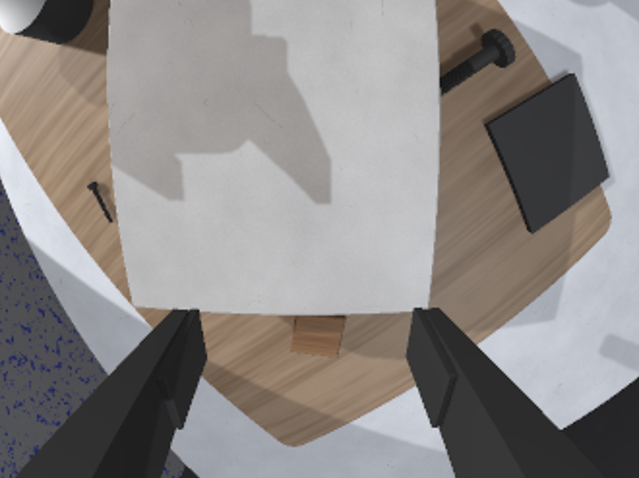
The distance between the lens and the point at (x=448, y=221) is 22 cm.
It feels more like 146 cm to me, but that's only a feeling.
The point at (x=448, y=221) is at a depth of 22 cm.
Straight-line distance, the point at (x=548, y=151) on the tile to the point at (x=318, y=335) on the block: 19 cm.
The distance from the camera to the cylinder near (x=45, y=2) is 13 cm.
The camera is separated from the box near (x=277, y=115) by 13 cm.
